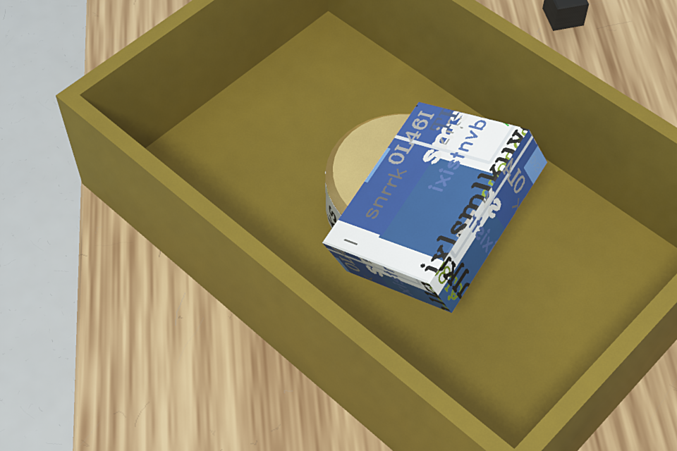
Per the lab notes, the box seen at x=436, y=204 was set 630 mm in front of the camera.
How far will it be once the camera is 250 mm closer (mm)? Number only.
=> 380
